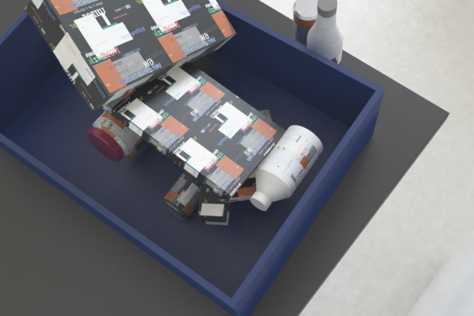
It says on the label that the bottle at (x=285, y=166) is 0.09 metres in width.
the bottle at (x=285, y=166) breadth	0.09 metres
